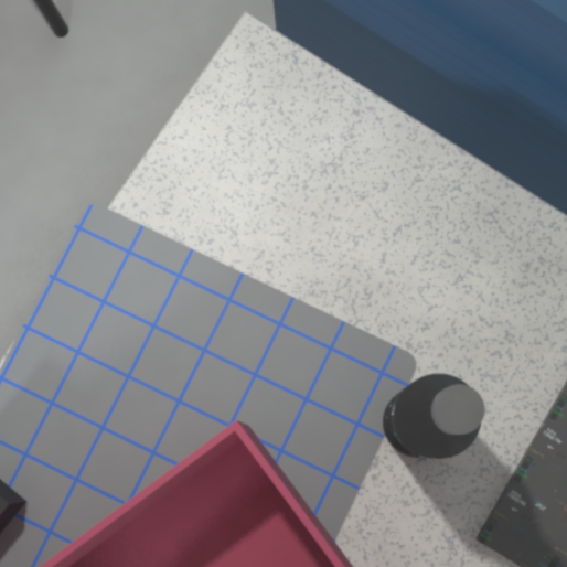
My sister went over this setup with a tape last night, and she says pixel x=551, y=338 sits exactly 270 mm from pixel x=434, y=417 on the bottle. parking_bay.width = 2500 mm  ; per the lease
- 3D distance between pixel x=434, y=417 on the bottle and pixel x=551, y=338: 270 mm
